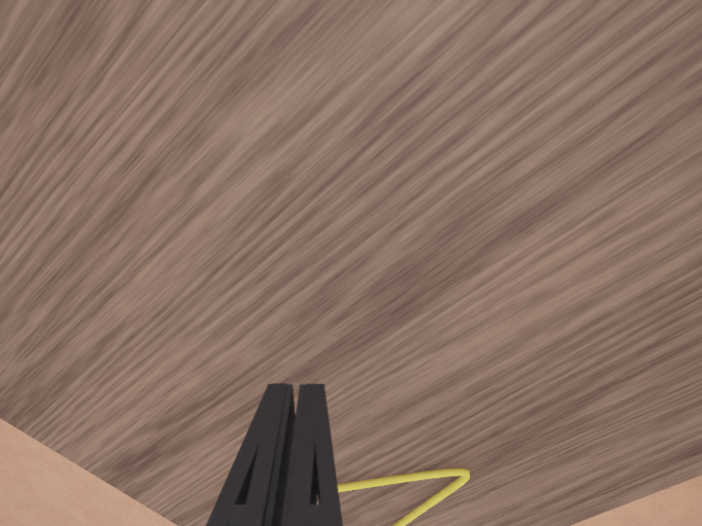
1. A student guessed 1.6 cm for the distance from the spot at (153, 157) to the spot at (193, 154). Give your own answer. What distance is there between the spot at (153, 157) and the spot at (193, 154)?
1.9 cm
